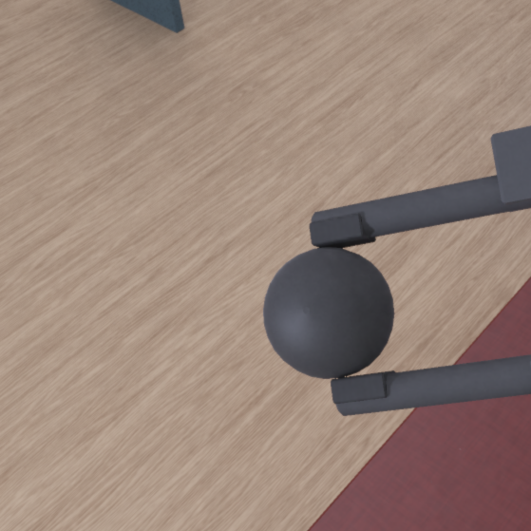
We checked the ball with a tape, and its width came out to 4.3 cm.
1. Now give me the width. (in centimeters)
4.3 cm.
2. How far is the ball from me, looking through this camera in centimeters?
24 cm.
